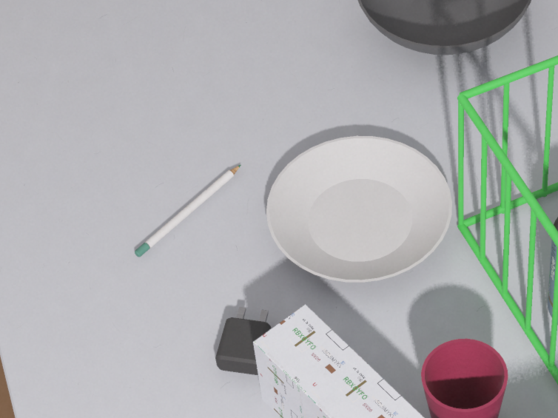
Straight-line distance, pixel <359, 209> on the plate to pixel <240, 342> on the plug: 0.2 m.
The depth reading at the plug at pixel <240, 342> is 1.7 m.
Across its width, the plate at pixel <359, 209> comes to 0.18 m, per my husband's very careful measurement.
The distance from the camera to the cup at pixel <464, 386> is 1.62 m.
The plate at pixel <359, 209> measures 0.18 m across.
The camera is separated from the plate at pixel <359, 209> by 1.79 m.
